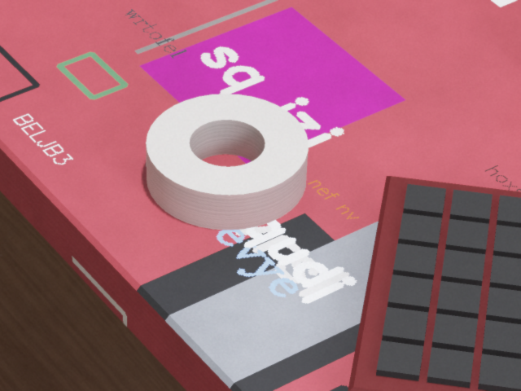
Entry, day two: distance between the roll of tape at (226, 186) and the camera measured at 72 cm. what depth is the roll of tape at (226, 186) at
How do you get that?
Depth ~ 72.0 cm (your figure)
There's nothing to calculate: the depth is 72.0 cm.
